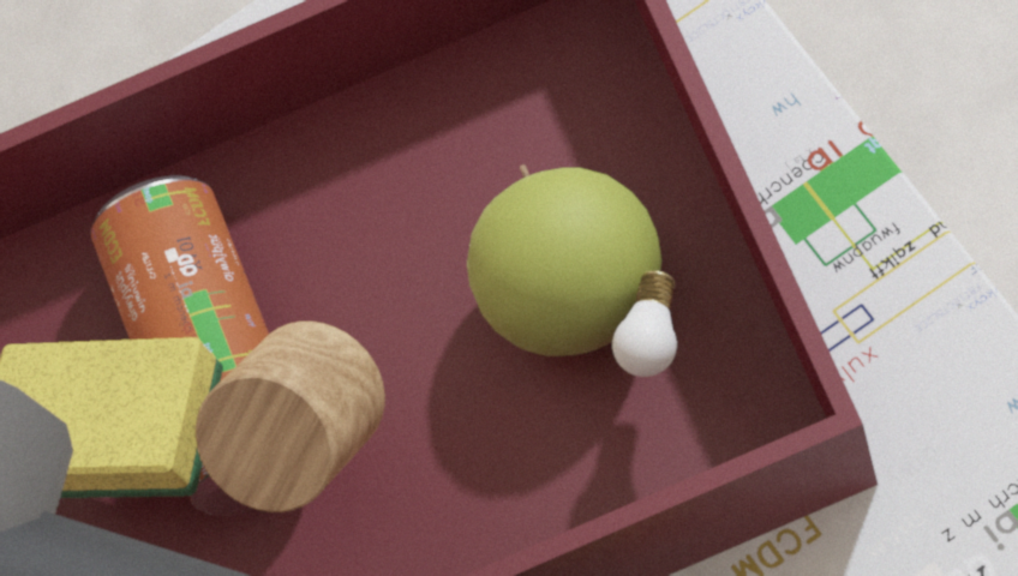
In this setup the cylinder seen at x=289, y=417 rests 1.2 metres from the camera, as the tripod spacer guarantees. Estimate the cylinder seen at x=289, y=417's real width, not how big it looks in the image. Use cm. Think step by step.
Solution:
Depth ~ 120.0 cm, as given
Endpoints: (239, 365), (341, 467)
Apparent size = sqrt((341 - 239)**2 + (467 - 365)**2) = 144 px
Focal length ~ 3750 px
True size = depth * apparent size / focal length = 120.0 * 144 / 3750 = 4.6 cm
